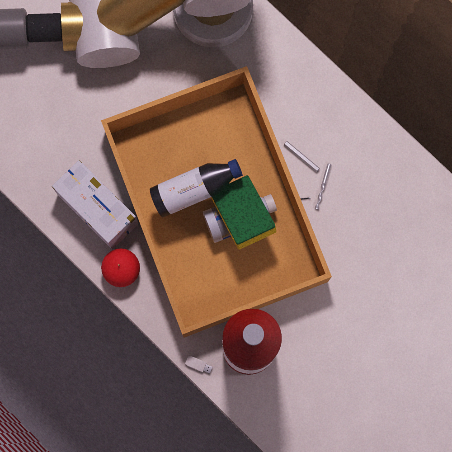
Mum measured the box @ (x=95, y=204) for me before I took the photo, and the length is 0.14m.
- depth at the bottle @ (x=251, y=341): 1.66m.
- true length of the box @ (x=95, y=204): 0.14m.
